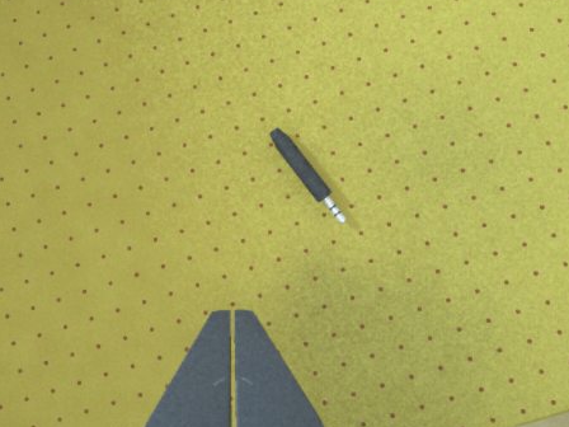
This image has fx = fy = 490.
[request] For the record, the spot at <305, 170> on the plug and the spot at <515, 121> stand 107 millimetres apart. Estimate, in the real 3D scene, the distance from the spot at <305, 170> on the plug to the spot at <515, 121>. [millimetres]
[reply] 107
